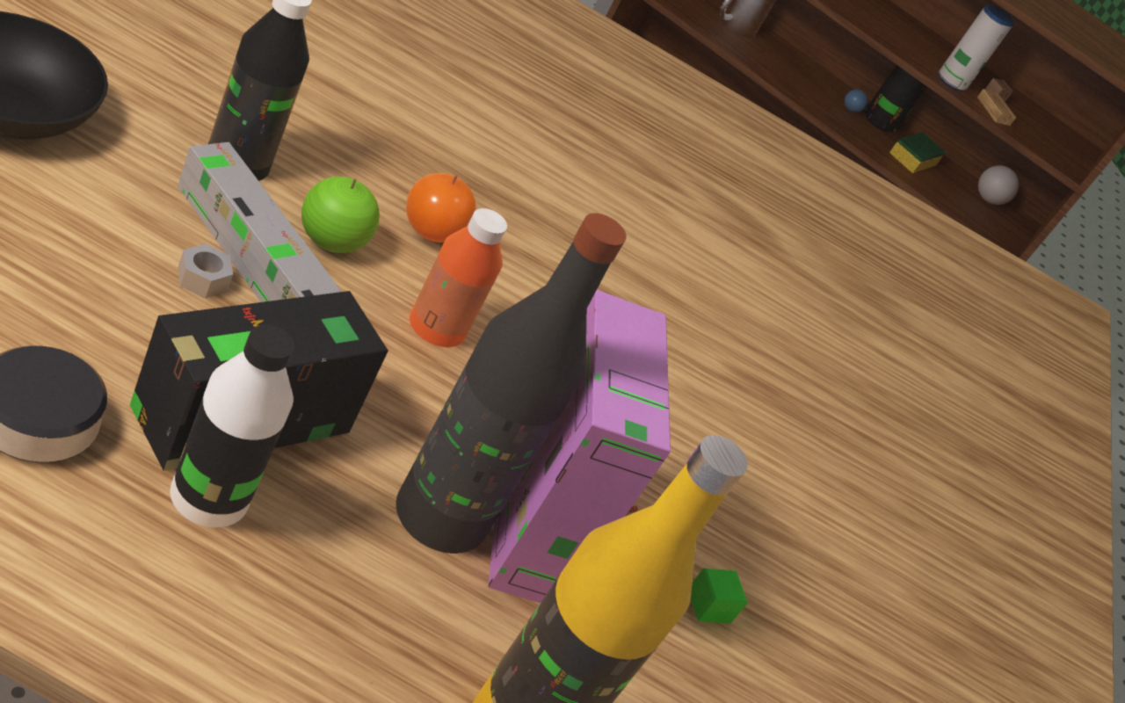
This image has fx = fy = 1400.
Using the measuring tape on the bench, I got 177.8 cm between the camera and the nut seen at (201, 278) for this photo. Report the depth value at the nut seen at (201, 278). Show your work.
Depth = 177.8 cm, as given
Answer: 177.8 cm
